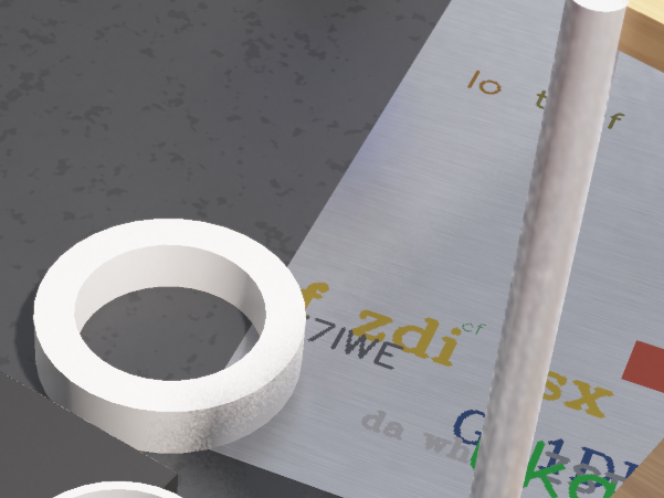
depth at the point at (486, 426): 58.1 cm
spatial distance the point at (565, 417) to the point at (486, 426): 20 cm
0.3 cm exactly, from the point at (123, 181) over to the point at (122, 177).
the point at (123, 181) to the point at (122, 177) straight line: 0.3 cm
